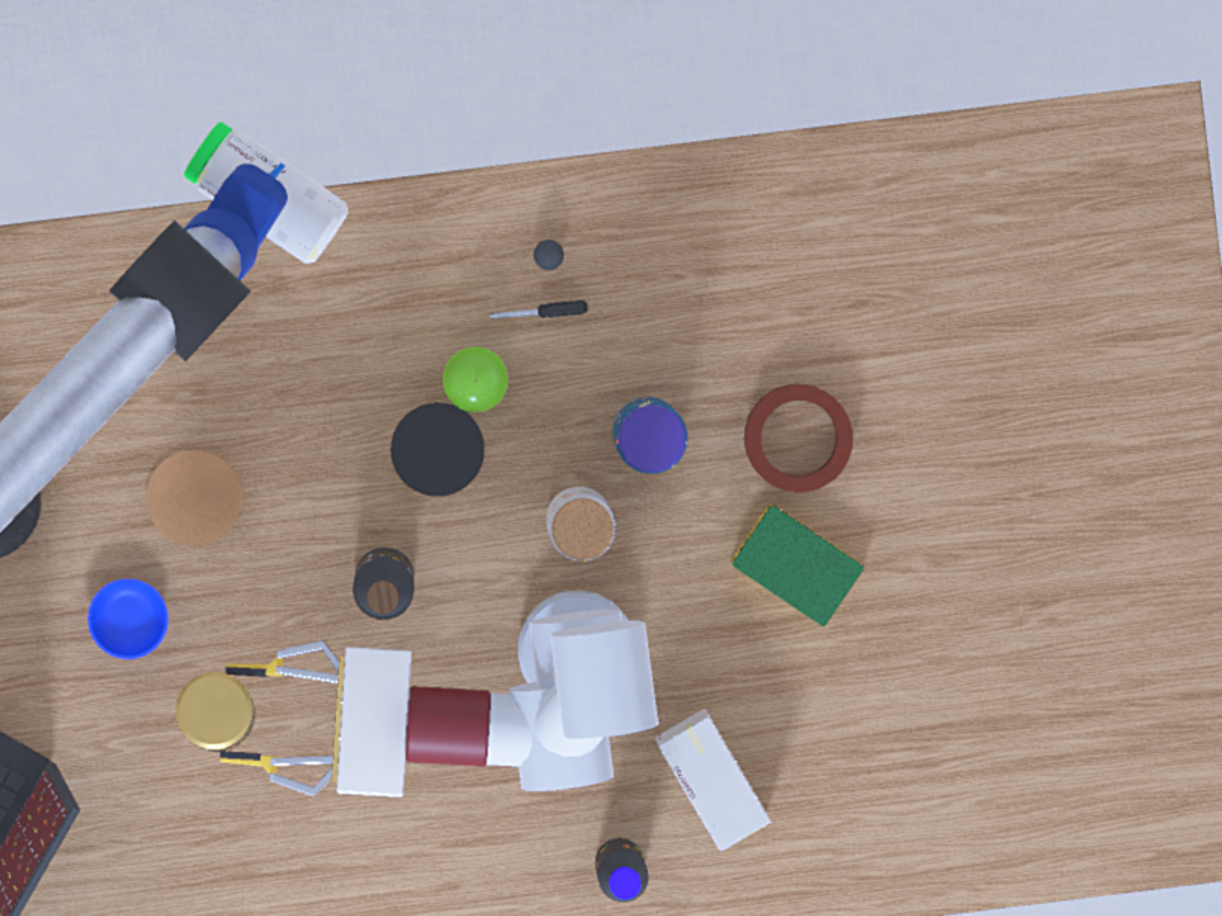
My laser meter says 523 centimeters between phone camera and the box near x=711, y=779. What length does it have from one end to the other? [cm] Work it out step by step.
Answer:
Distance from the camera ≈ 523.0 cm, as given
Edge pixels: (679, 723), (745, 836)
Span in pixels = √((745 − 679)² + (836 − 723)²) = 131 px
Focal length ≈ 5290 px
Real span = distance from the camera × span in pixels / focal length = 523.0 × 131 / 5290 = 13.0 cm
